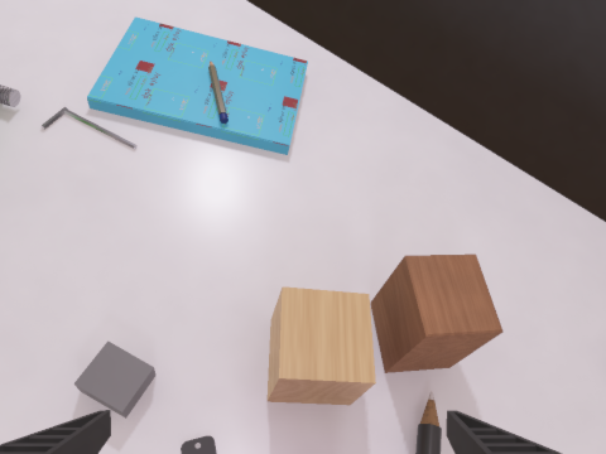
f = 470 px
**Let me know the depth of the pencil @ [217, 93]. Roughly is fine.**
Approximately 48 cm

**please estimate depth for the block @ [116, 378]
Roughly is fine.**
Approximately 32 cm

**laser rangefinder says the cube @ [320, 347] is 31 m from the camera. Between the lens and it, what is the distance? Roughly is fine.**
31 m can't be right. It looks like about 31 cm.

